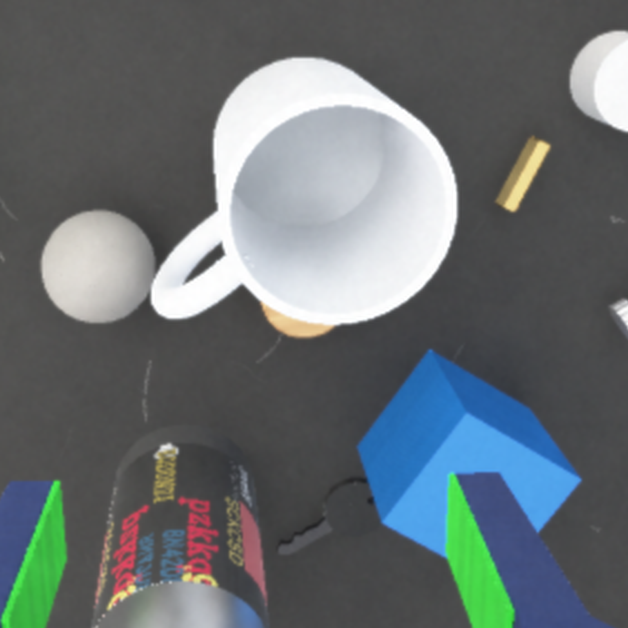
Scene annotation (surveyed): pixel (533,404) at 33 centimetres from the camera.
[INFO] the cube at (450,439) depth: 27.8 centimetres
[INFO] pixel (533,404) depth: 33 centimetres
